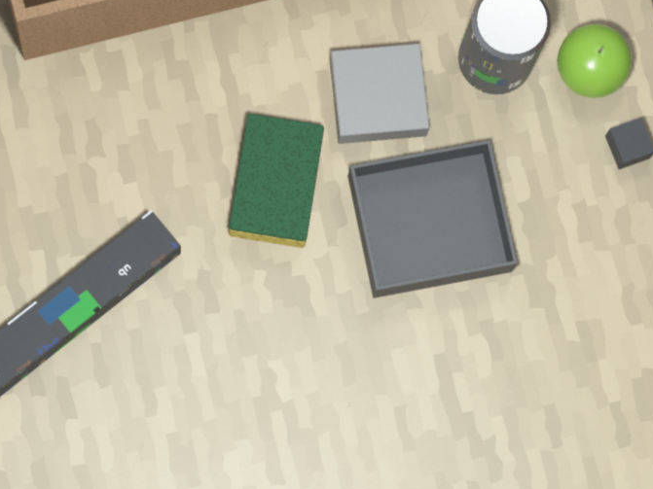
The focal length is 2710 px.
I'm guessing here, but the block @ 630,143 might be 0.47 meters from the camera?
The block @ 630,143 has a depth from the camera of 2.34 meters.
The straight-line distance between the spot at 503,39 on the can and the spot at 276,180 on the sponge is 0.23 meters.
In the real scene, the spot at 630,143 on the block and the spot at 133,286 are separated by 0.44 meters, point to point.
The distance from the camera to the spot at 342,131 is 2.32 meters.
